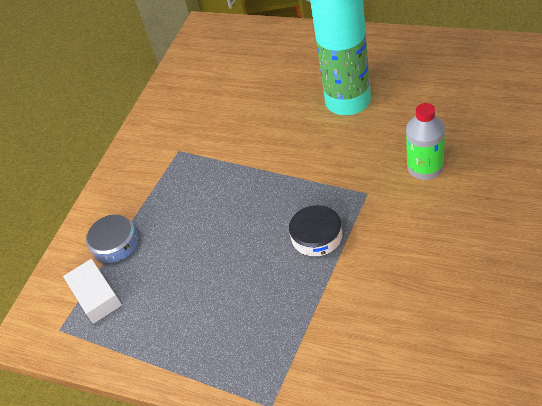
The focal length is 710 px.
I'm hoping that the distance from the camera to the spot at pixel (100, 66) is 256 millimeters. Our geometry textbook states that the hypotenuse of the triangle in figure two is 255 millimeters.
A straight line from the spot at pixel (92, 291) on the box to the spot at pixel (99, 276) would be 28 millimeters long.
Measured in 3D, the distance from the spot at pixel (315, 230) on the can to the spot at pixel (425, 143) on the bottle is 226 millimeters.
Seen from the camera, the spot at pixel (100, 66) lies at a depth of 3068 millimeters.
